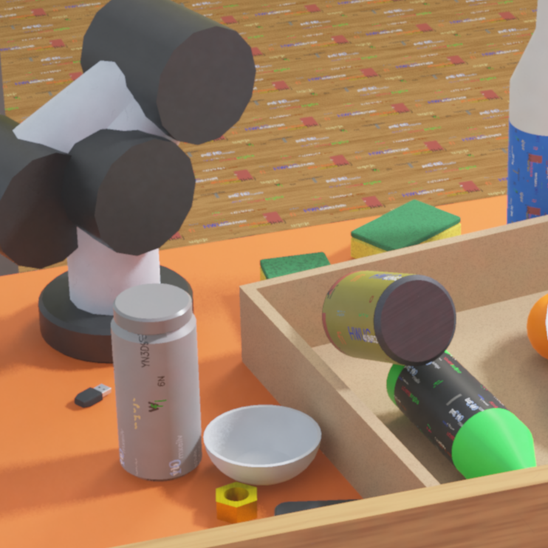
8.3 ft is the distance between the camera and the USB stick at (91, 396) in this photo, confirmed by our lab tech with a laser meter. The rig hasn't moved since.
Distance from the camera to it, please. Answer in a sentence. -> The distance from the camera to the USB stick at (91, 396) is 8.3 ft.
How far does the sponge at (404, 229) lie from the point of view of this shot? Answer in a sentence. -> The scene depth at the sponge at (404, 229) is 9.2 ft.
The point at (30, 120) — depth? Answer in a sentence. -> The point at (30, 120) is at a depth of 8.4 ft.
